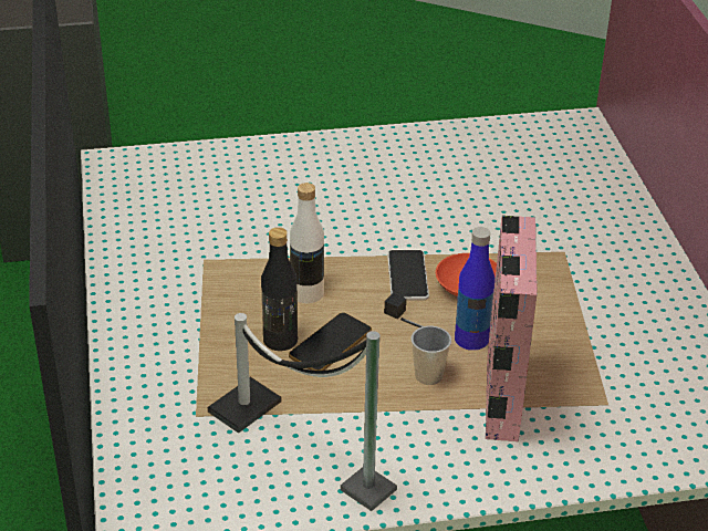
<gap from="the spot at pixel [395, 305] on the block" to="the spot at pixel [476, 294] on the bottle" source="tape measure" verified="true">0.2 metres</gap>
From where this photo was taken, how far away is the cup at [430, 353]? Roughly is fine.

2.5 metres.

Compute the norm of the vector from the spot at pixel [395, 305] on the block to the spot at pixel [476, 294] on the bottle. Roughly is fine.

0.2 metres.

